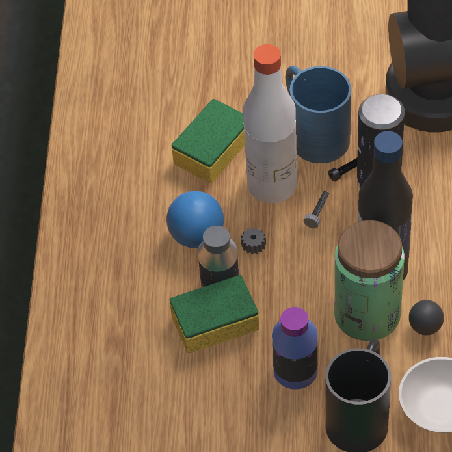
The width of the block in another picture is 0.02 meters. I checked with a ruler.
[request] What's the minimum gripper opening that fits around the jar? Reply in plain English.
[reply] About 0.07 meters across.
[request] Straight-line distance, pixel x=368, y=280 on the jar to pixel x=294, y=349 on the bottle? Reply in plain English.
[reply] Around 0.11 meters, point to point.
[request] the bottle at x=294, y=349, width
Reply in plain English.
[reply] 0.05 meters
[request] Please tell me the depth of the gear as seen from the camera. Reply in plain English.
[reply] The depth is 2.09 meters.
